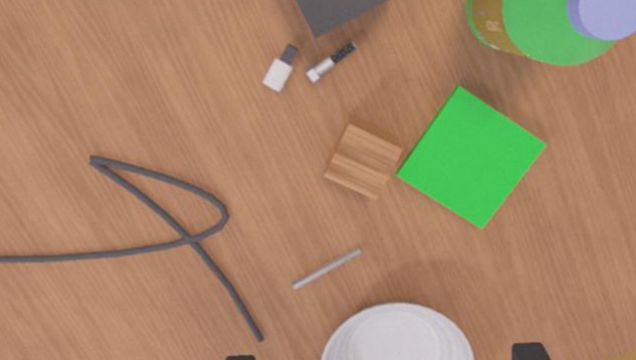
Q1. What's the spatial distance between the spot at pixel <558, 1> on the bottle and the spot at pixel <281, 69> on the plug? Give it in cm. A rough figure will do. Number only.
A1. 19

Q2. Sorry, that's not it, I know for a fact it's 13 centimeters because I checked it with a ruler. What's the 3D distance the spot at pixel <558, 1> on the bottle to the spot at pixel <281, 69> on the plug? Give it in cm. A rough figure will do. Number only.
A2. 13

